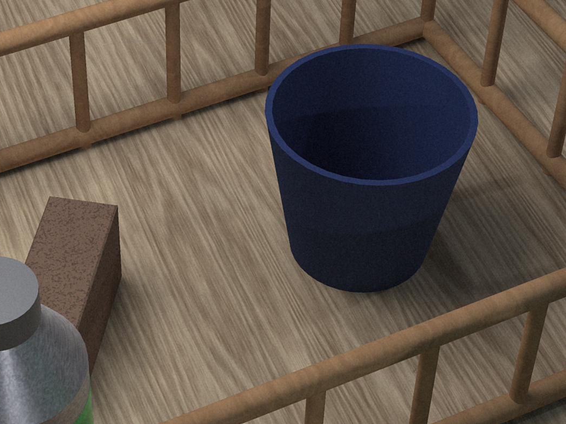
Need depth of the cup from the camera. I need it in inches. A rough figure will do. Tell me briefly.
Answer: Close to 27in.
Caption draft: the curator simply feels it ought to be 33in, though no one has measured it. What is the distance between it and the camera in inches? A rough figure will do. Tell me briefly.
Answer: Its depth is about 27in.
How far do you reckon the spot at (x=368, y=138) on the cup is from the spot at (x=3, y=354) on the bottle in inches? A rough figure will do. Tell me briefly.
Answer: Somewhere around 10in.
